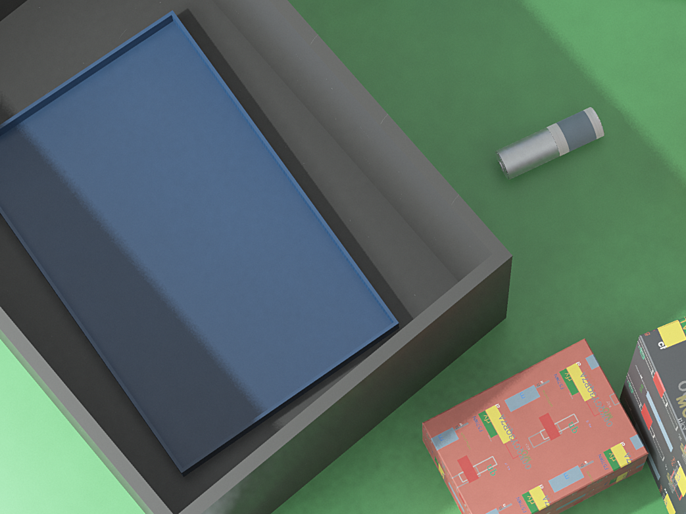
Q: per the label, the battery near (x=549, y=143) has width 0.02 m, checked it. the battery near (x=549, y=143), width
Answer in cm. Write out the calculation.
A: Actual size ≈ 2.0 cm (your figure)
Answer: 2.0 cm
